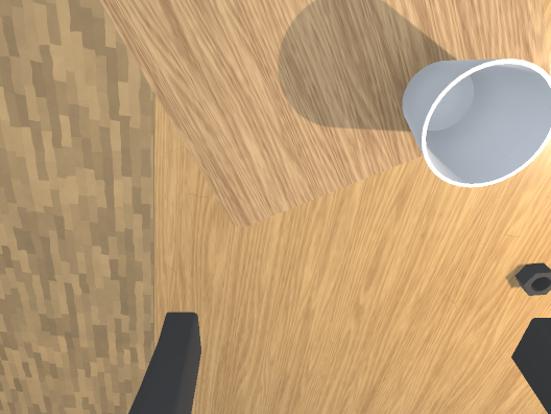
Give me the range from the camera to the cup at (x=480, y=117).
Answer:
Looks like 13.2 in.
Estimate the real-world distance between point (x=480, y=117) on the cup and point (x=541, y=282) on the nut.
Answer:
I get 9.2 in.
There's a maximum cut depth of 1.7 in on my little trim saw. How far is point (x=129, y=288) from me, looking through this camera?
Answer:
It's roughly 53.9 in from the lens.
